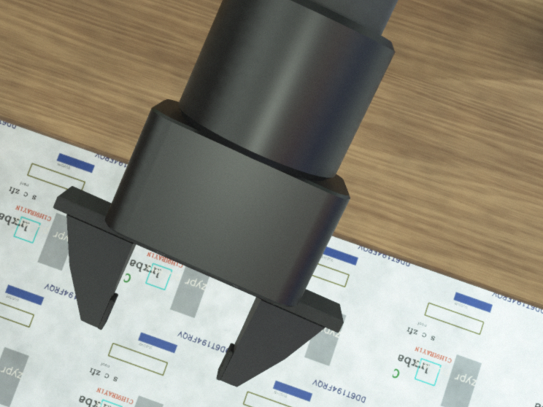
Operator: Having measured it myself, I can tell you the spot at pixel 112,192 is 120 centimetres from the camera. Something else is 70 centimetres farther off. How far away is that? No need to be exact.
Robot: That would be 190 centimetres.
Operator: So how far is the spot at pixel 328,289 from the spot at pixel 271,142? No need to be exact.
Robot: Straight line: 98 centimetres.
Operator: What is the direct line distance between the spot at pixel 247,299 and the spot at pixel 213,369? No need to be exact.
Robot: It comes to 12 centimetres.
